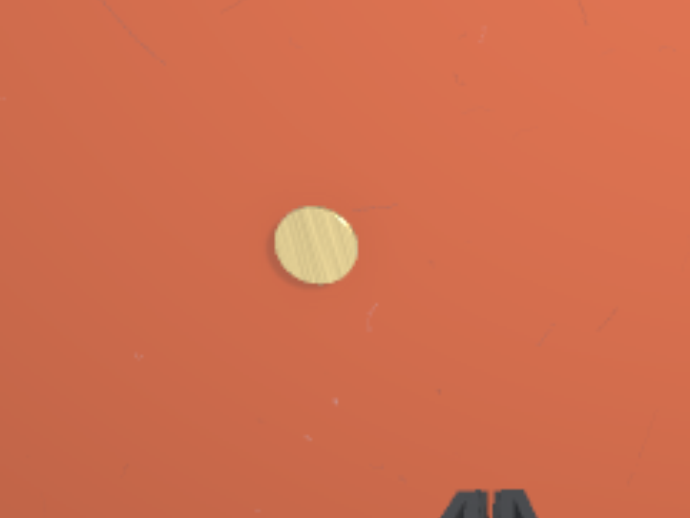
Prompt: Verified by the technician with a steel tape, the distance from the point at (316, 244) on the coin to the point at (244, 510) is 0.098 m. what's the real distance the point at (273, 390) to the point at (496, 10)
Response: 0.128 m

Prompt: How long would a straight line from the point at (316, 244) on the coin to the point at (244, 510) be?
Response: 0.098 m

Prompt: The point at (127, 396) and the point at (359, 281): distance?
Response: 0.082 m

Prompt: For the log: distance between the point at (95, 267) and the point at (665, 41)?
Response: 0.166 m

